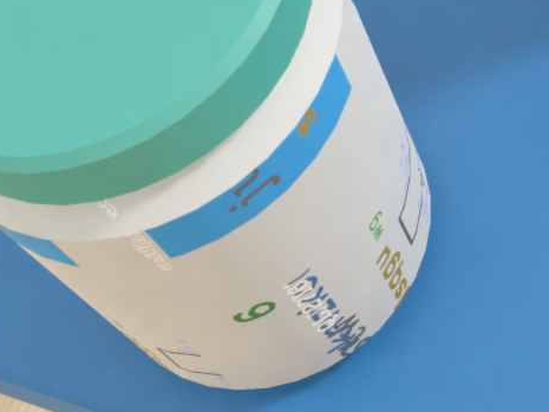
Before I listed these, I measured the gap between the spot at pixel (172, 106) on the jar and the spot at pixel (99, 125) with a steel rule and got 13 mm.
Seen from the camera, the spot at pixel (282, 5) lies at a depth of 179 mm.
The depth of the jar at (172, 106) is 172 mm.
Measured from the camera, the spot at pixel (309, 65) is 190 mm away.
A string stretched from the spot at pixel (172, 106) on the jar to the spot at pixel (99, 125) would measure 13 mm.
